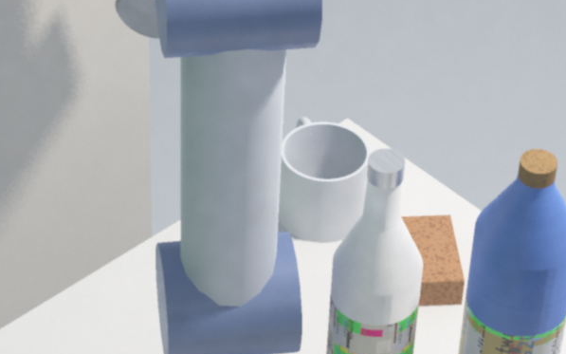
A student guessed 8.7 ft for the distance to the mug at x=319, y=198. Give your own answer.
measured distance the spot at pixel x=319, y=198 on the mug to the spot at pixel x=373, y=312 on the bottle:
0.9 ft.
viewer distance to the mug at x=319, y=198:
6.4 ft.
